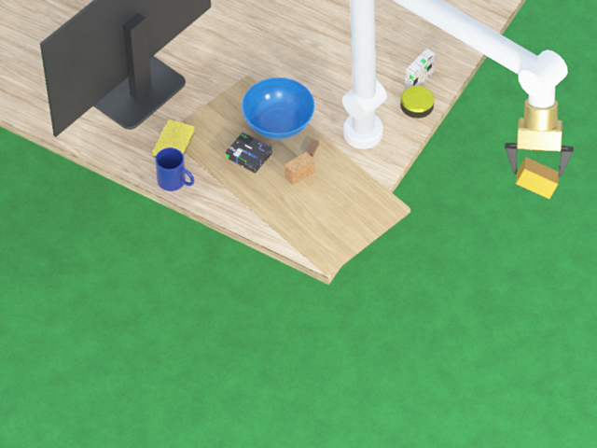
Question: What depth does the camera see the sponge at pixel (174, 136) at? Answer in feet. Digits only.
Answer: 17.3

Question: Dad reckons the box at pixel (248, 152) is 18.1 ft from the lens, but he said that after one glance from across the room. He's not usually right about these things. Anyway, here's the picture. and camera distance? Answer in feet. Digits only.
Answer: 17.2

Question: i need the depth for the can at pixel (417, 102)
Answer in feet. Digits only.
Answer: 17.5

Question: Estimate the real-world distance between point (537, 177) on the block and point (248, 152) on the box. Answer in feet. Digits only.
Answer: 2.6

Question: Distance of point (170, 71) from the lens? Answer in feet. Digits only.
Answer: 17.8

